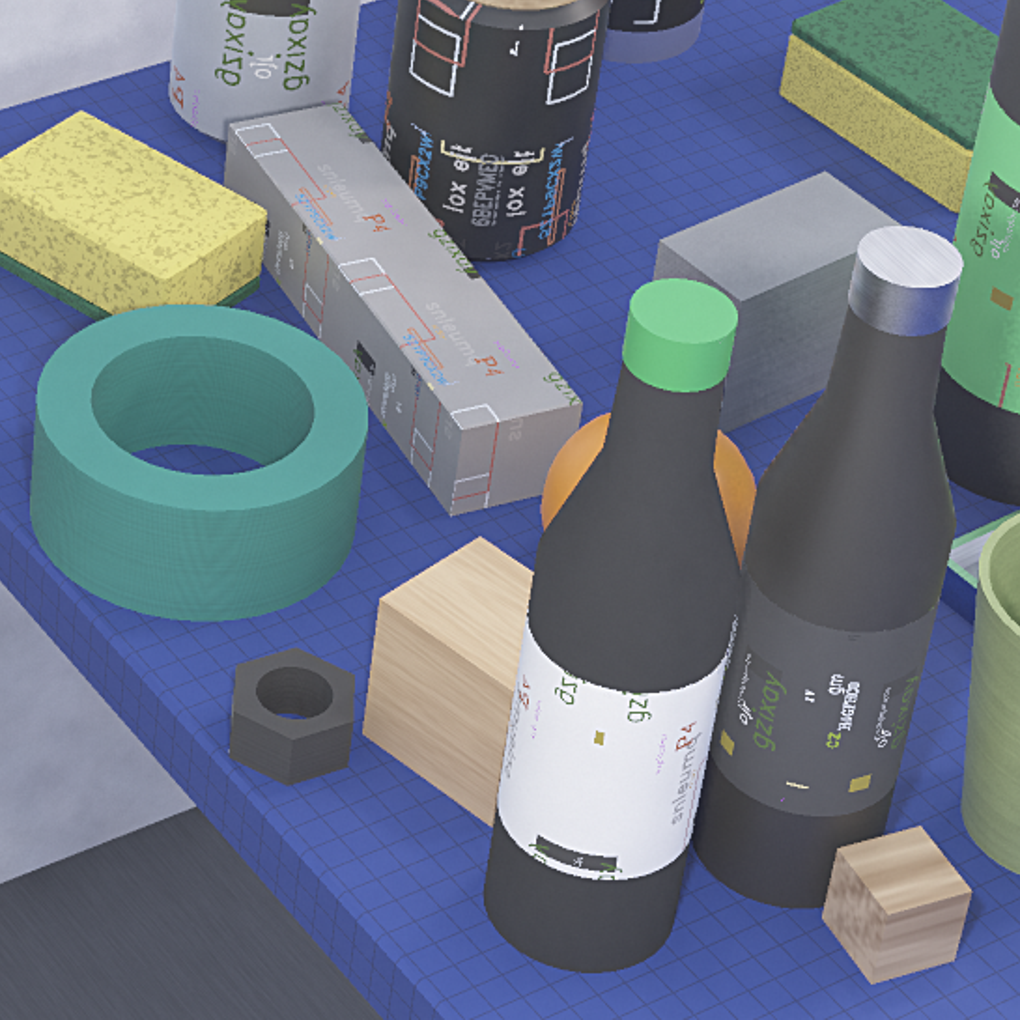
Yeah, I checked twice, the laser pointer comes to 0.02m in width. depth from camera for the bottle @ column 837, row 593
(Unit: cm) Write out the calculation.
Actual size ≈ 5.9 cm
Opposite edges: (746, 545), (941, 588)
Size in pixels = √((941 - 746)² + (588 - 545)²) = 200 px
Focal length ≈ 4120 px
Depth = focal length · actual size / size in pixels = 4120 · 5.9 / 200 = 121.5 cm
